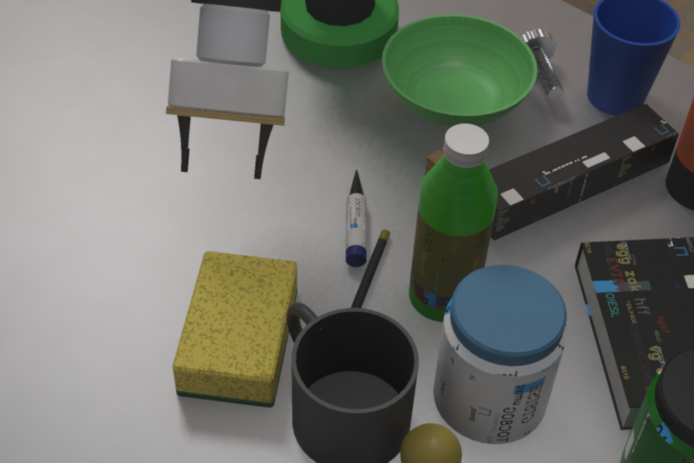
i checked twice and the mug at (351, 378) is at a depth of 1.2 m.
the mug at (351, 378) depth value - 1.2 m.
